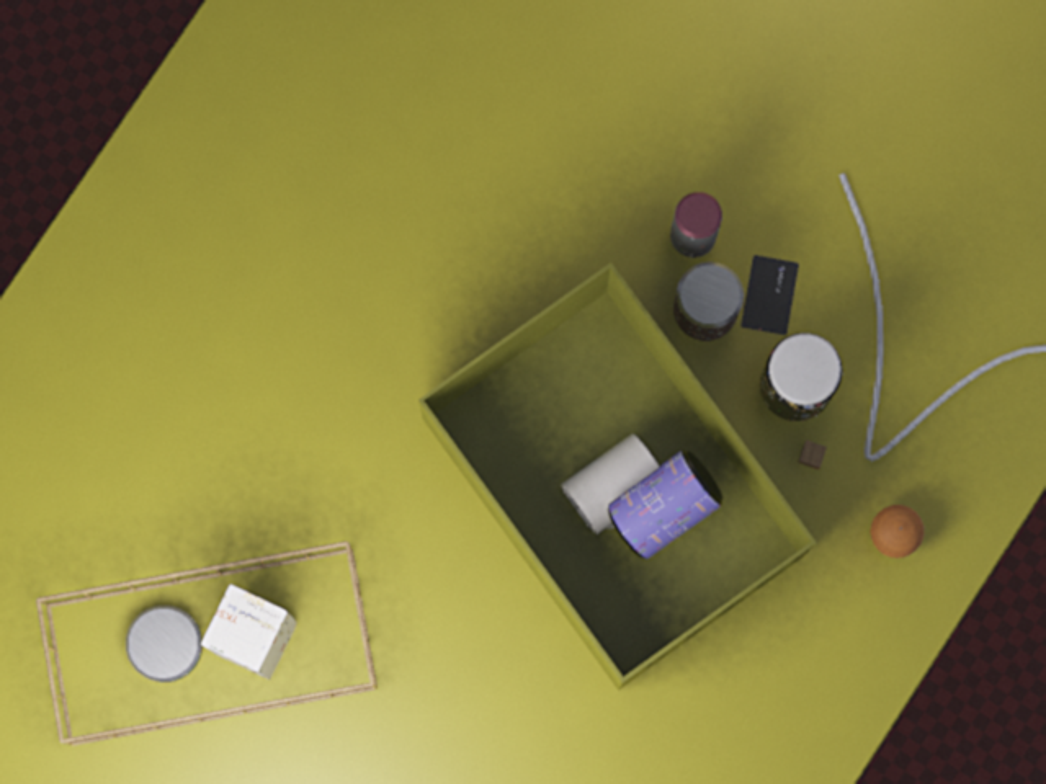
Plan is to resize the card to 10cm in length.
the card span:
8cm
